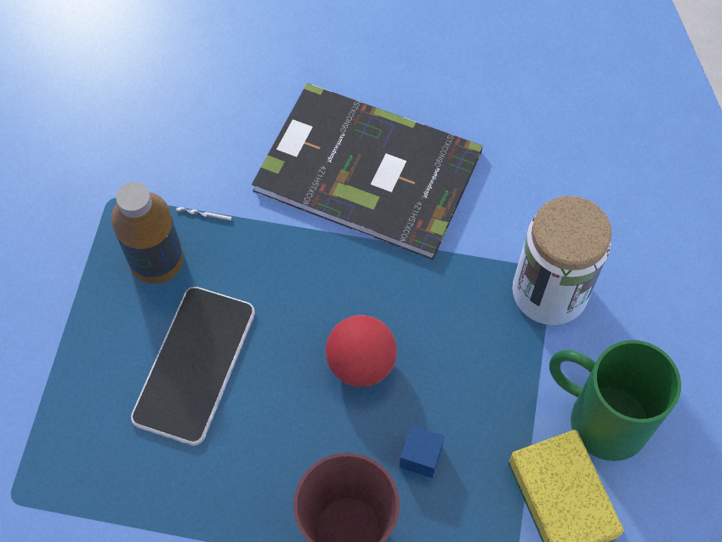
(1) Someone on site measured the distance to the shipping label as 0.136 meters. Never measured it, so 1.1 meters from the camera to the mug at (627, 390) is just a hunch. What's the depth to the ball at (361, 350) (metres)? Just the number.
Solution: 0.999
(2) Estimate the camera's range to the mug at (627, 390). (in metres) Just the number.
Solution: 1.042
